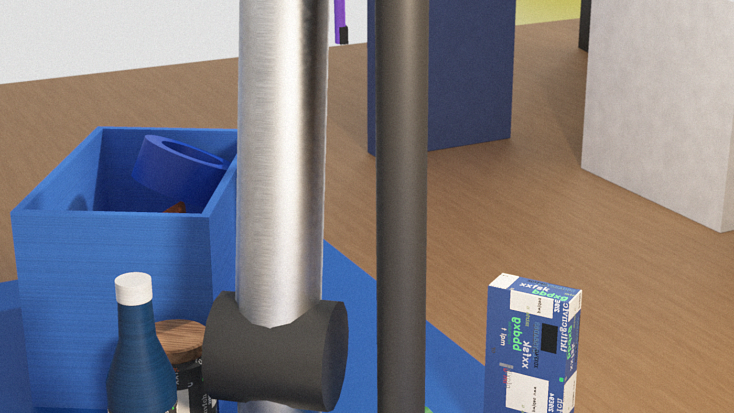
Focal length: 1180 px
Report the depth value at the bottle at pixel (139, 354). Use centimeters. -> 99 centimetres
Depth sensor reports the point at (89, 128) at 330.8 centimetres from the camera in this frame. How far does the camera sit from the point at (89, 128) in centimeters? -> 330.8 centimetres
